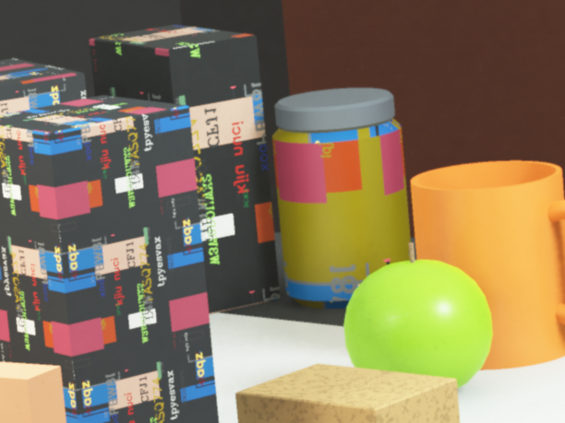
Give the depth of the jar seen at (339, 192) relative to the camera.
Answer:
~1.97 metres.
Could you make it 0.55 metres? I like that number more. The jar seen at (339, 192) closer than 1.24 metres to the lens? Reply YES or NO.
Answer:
NO.
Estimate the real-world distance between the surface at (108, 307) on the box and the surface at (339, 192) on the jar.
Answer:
~0.49 metres.
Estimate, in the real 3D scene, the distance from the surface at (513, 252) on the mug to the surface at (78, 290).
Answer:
~0.37 metres.
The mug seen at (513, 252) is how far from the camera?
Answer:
~1.79 metres.
